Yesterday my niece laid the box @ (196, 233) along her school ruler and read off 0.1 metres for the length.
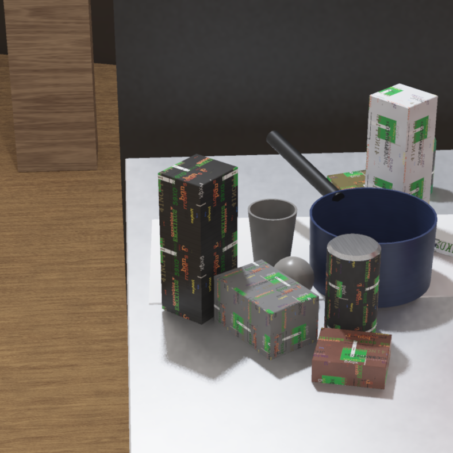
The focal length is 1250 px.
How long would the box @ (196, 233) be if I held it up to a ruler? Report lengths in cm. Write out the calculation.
True size ≈ 10.0 cm (as stated)
Answer: 10.0 cm
